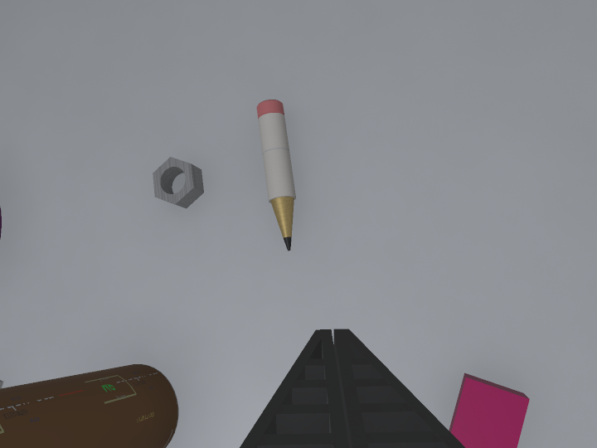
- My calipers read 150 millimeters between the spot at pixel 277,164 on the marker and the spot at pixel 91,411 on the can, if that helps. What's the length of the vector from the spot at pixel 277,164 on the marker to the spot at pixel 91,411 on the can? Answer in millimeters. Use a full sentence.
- The segment joining the spot at pixel 277,164 on the marker and the spot at pixel 91,411 on the can has a length of 150 millimeters.
